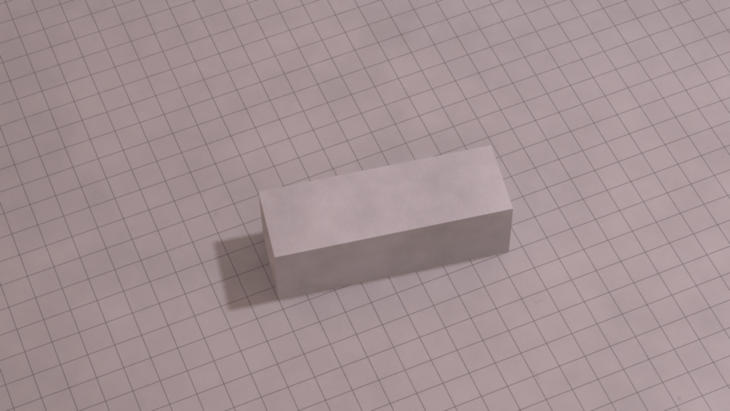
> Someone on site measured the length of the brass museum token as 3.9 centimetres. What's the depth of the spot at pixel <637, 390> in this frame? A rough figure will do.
About 102 centimetres
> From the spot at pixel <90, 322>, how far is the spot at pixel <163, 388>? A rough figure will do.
About 7 centimetres
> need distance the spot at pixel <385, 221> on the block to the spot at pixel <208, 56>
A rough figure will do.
About 21 centimetres
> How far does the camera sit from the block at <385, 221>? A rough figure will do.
About 104 centimetres
